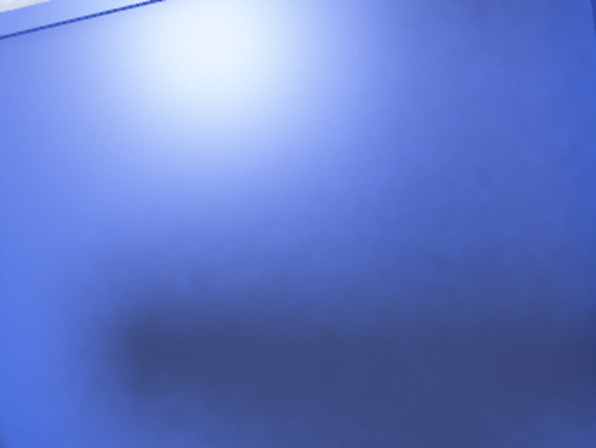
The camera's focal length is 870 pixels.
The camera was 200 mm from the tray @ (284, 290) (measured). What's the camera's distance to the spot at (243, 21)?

It's 184 mm away.

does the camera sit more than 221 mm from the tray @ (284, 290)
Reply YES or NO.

NO

